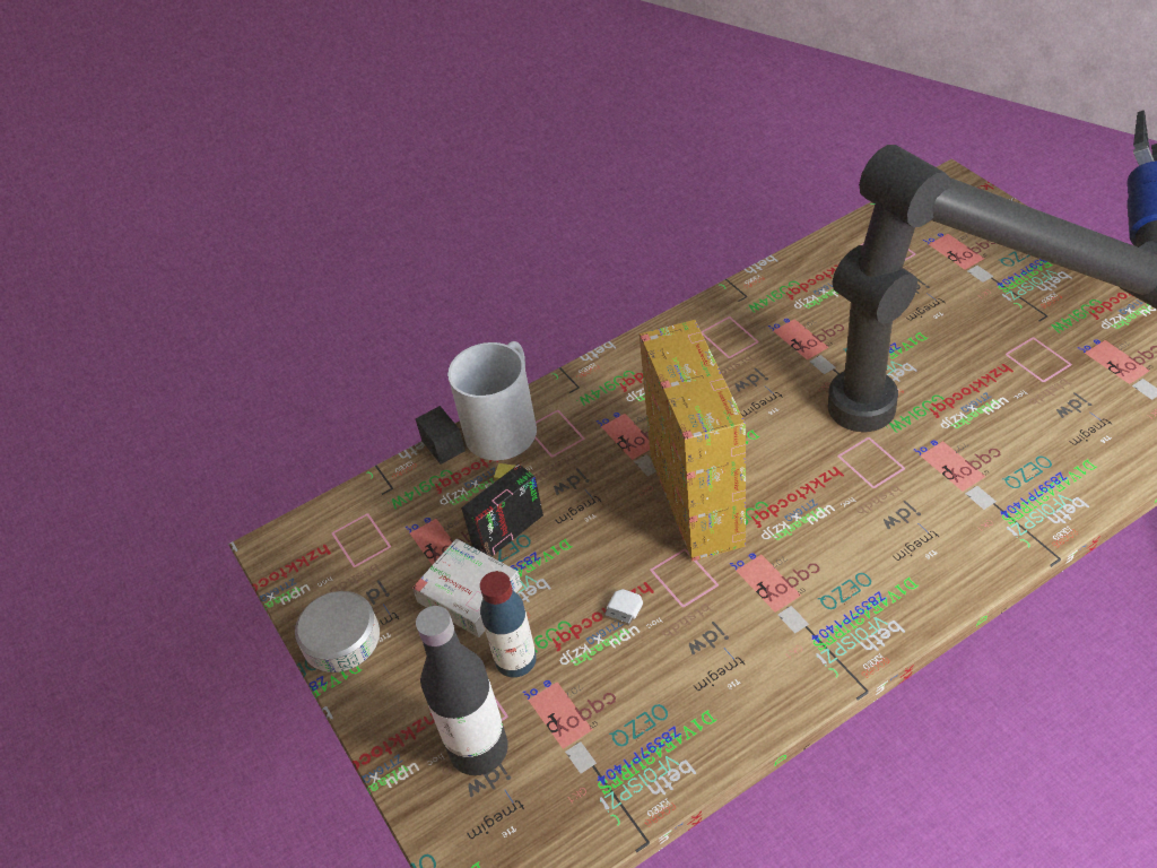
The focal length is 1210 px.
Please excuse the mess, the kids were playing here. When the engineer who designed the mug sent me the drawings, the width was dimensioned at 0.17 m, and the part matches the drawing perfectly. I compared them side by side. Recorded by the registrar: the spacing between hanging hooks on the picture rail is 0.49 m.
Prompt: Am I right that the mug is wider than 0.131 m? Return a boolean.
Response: True

